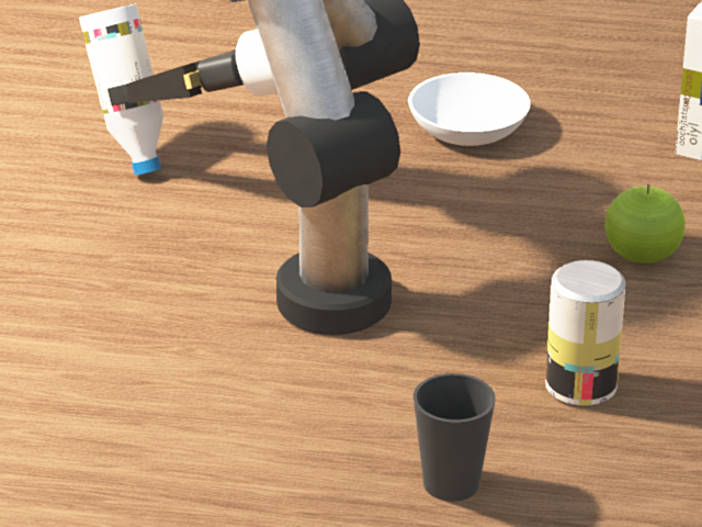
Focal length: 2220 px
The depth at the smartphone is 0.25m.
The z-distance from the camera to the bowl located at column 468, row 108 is 2.49m.
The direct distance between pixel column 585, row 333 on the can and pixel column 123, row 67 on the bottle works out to 0.62m.
